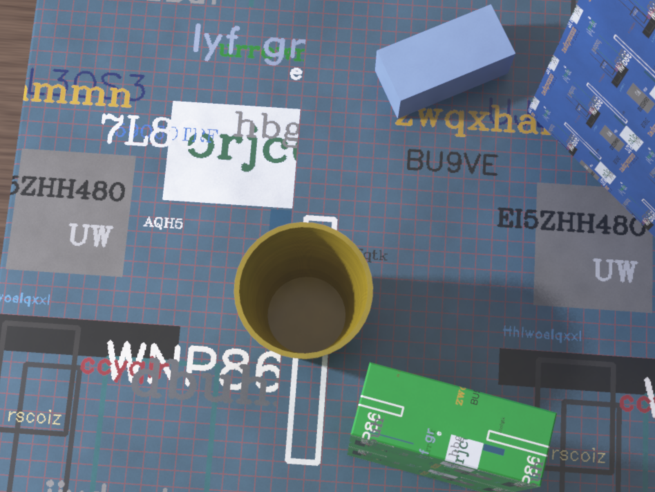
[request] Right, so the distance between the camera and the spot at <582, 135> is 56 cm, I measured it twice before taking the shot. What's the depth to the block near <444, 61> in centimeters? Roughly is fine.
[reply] 57
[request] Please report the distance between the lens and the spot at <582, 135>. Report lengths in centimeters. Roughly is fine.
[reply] 56
